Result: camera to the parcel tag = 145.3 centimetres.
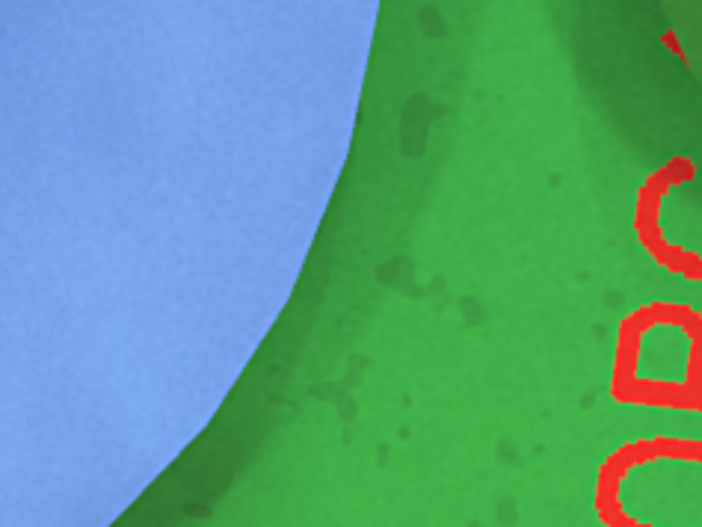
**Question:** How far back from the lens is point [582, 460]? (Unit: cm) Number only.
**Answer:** 25.3

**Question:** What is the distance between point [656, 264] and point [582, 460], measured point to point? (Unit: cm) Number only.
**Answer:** 3.1

